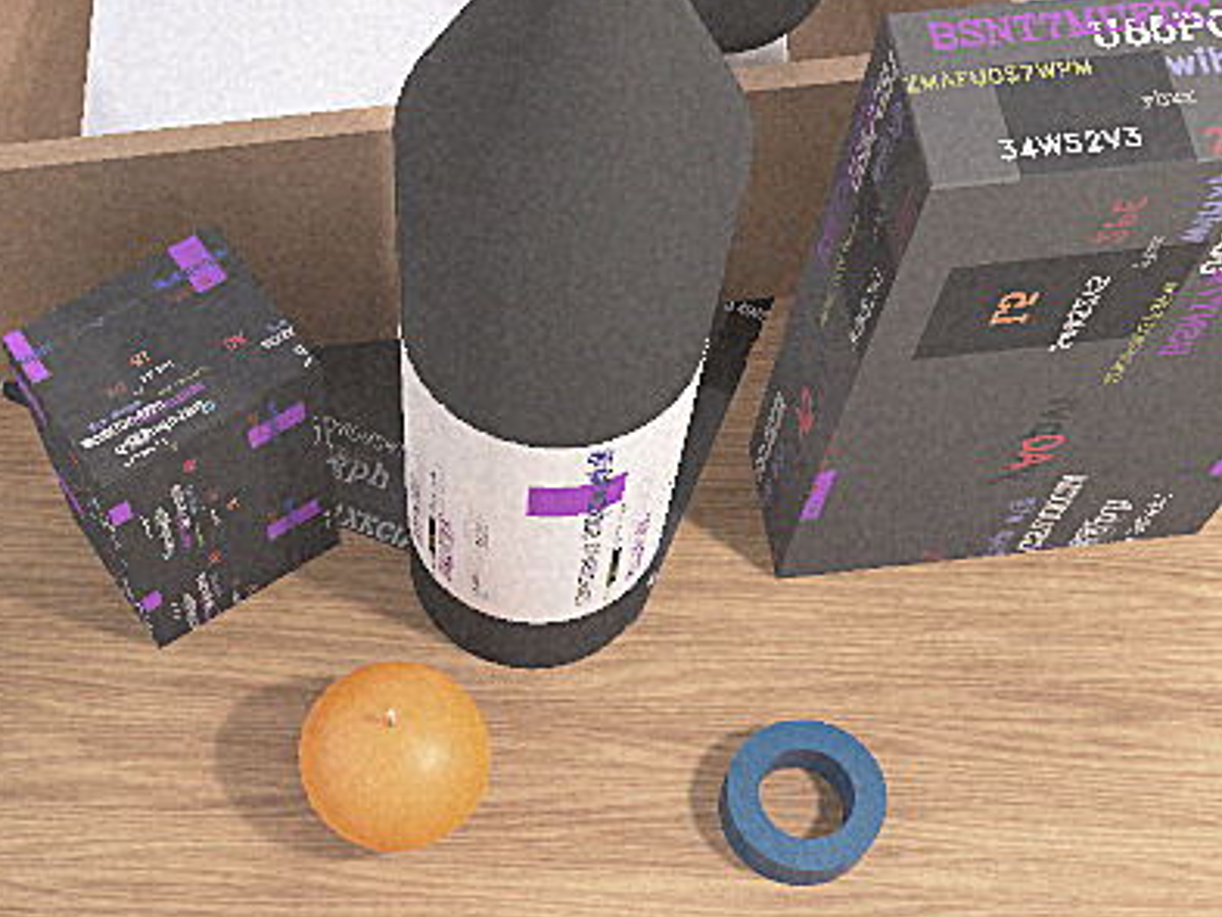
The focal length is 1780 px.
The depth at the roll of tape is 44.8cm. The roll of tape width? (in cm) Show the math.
Depth ≈ 44.8 cm (from the question)
Opposite edges: (733, 757), (868, 847)
Span in pixels = √((868 - 733)² + (847 - 757)²) = 162 px
Physical span = depth × span in pixels / focal length = 44.8 × 162 / 1780 = 4.1 cm
